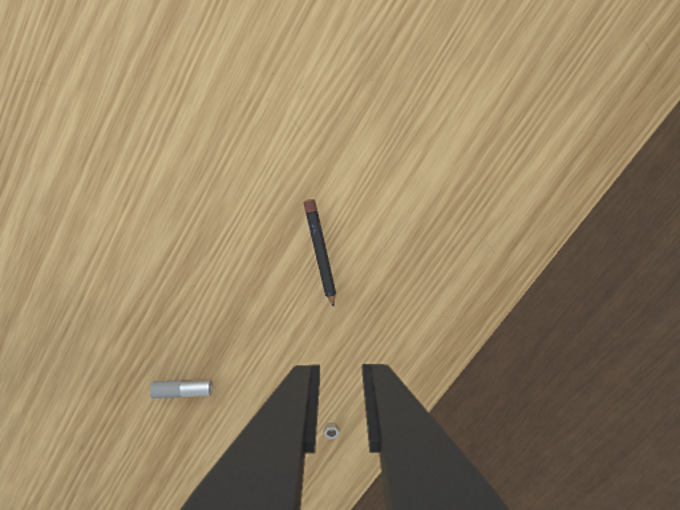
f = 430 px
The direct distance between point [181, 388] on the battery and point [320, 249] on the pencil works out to 17.2 cm.
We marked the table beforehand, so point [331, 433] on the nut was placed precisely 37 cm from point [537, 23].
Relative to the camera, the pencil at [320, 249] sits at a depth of 33.6 cm.
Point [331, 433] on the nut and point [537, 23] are 37 cm apart.
